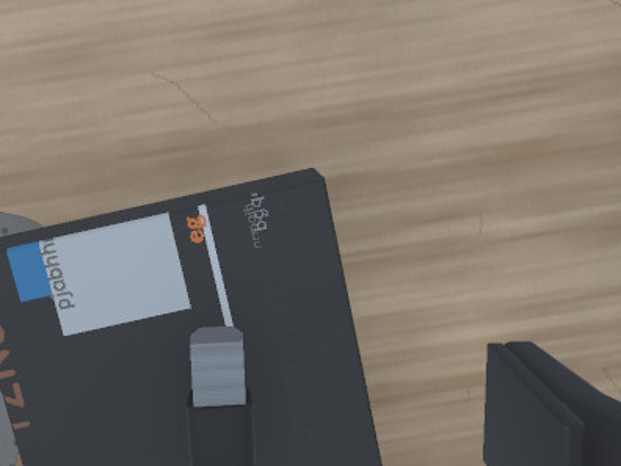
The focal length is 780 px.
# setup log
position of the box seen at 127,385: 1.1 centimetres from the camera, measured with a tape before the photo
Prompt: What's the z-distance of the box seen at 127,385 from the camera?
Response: It looks closer to 20.7 centimetres, so I'd double-check that 1.1 centimetres.

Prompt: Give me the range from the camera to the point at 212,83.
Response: around 22 centimetres

